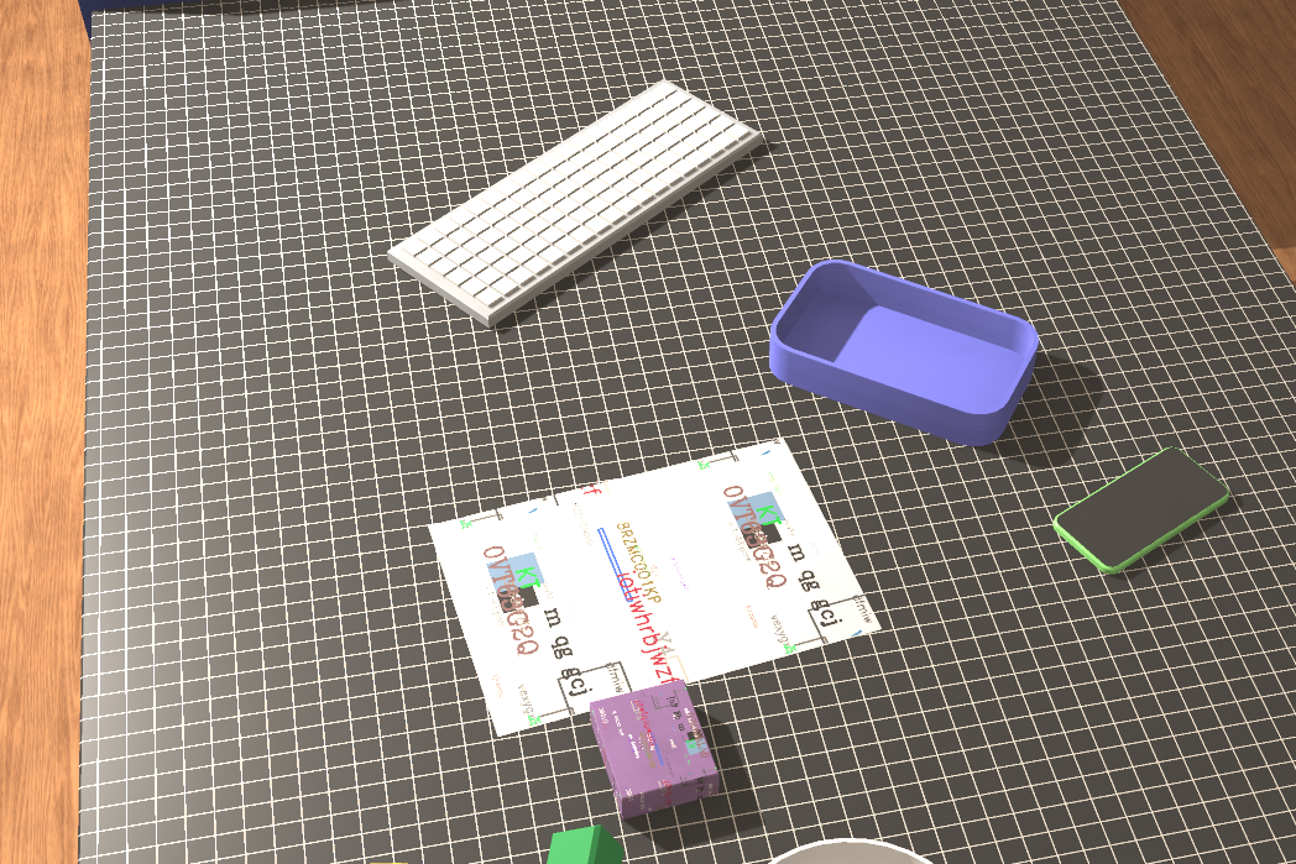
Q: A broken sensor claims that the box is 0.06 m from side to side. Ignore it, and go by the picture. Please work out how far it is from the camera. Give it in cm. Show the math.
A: Real span ≈ 7.1 cm
Endpoints: (605, 764), (703, 732)
Apparent span = √((703 - 605)² + (764 - 732)²) = 103 px
Focal length ≈ 1860 px
Distance = focal length × real span / apparent span = 1860 × 7.1 / 103 = 128.2 cm
